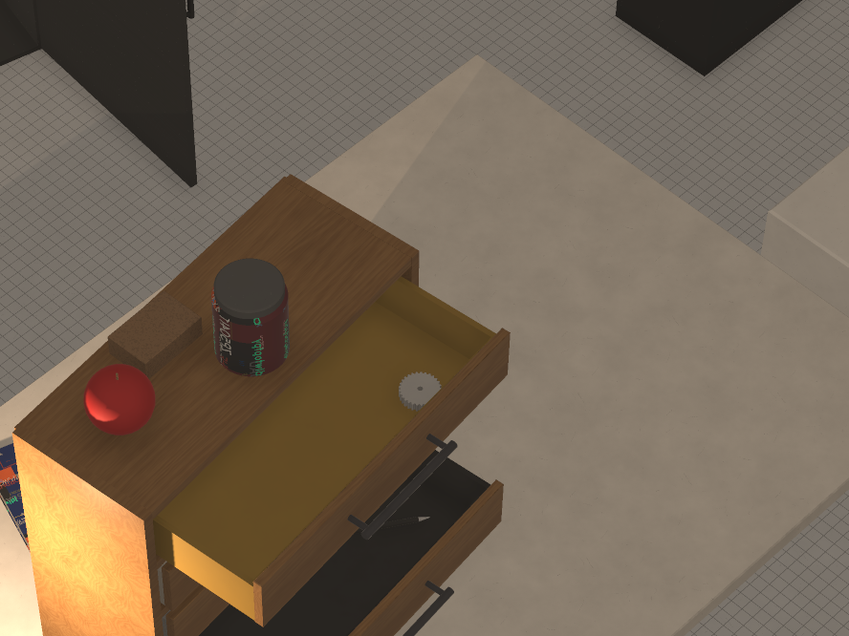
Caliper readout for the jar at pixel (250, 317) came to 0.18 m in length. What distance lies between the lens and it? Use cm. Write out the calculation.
Real size ~ 18.0 cm (your figure)
Opposite edges: (248, 259), (252, 375)
Apparent size = sqrt((252 - 248)**2 + (375 - 259)**2) = 116 px
Focal length ~ 3020 px
Depth = focal length * real size / apparent size = 3020 * 18.0 / 116 = 468.6 cm
